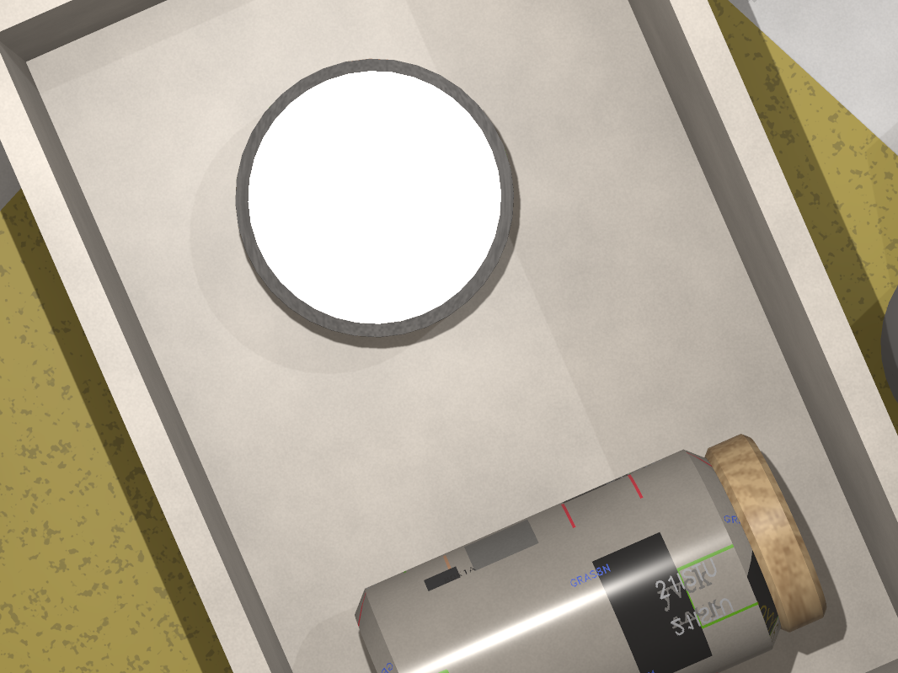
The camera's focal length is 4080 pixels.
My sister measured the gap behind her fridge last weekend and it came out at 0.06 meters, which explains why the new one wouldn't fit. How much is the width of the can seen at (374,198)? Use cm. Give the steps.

Distance ≈ 124.4 cm
Edge pixels: (236, 197), (513, 197)
Size in the image = 513 − 236 = 277 px
True size = distance × size in the image / focal length = 124.4 × 277 / 4080 = 8.4 cm
